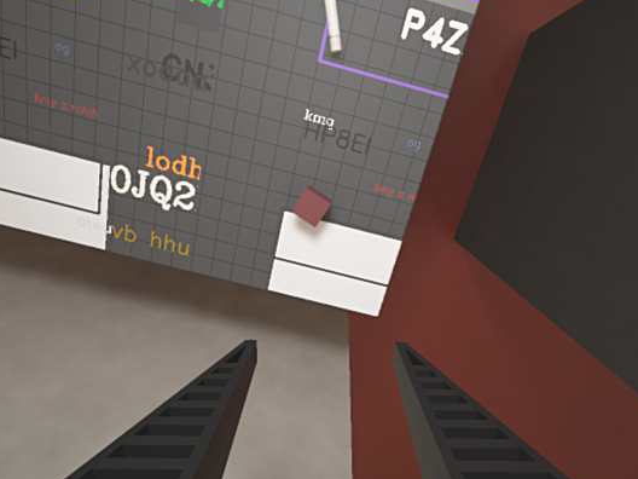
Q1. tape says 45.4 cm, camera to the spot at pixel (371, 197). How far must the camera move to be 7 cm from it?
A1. 38.4 cm

